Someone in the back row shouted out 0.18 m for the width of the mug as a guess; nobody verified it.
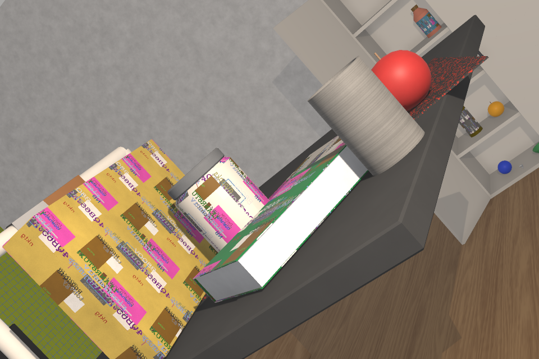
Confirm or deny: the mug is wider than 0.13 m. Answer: No
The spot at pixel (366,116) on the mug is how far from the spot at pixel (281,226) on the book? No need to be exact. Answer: It comes to 0.13 m.
